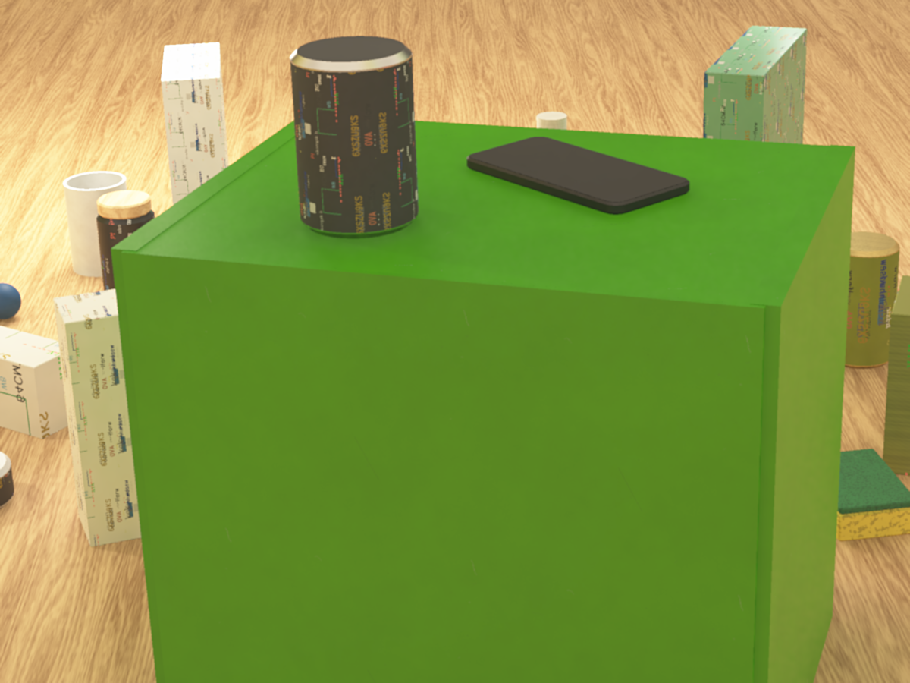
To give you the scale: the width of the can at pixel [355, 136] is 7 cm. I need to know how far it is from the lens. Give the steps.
Physical span ~ 7.0 cm (from the question)
Endpoints: (295, 140), (415, 133)
Apparent span = sqrt((415 - 295)**2 + (140 - 133)**2) = 120 px
Focal length ~ 1940 px
Depth = focal length * physical span / apparent span = 1940 * 7.0 / 120 = 113.2 cm
